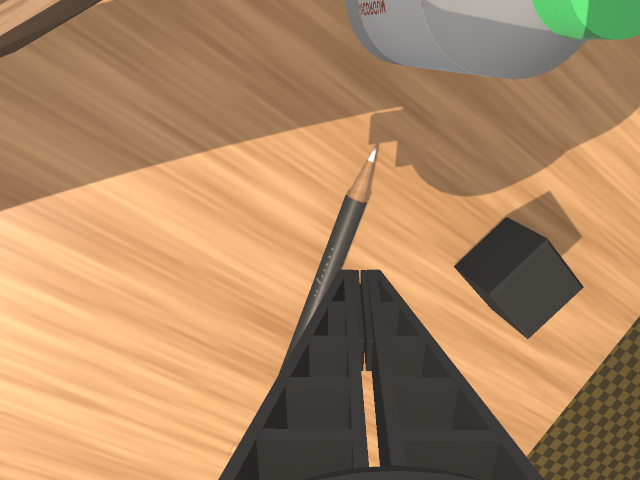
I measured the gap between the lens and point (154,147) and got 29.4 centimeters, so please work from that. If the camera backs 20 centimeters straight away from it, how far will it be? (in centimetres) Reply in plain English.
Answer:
Going by the figure you gave, it's 49.4 centimeters.
